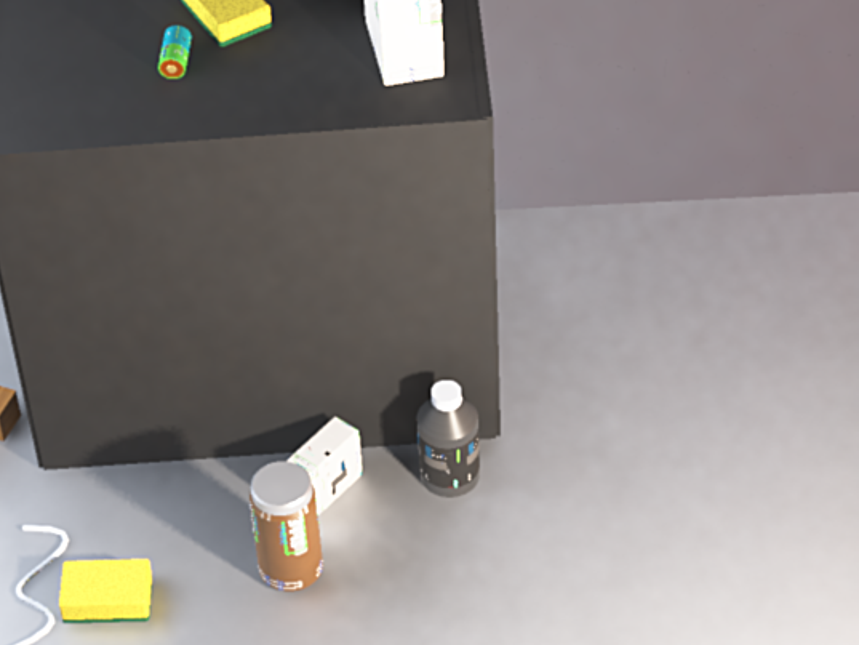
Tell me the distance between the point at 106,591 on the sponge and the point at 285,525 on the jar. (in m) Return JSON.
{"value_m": 0.2}
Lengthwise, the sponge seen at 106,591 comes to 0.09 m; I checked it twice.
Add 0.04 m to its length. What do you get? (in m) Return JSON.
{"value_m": 0.13}
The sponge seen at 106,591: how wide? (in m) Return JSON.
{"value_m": 0.06}
